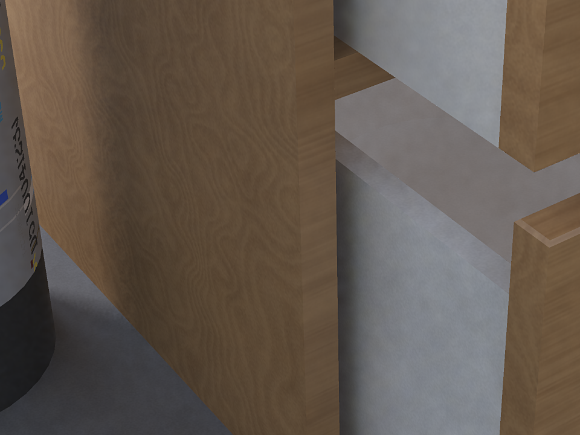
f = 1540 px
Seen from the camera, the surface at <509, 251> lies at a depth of 54 cm.
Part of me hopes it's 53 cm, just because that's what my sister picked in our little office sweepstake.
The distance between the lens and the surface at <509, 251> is 54 cm.
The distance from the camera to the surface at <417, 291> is 40 cm.
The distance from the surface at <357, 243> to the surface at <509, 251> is 13 cm.
